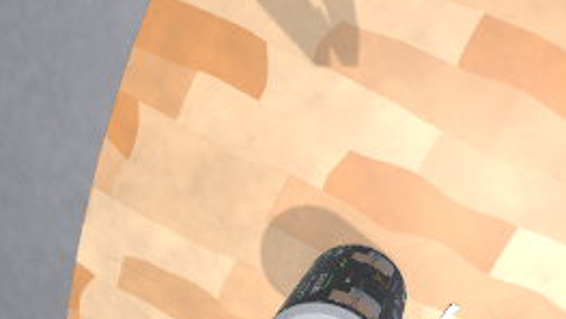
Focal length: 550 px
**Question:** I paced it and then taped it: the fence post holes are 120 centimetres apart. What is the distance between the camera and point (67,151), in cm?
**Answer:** 159.8 centimeters.

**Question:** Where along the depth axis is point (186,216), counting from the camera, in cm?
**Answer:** 42.1 centimeters.

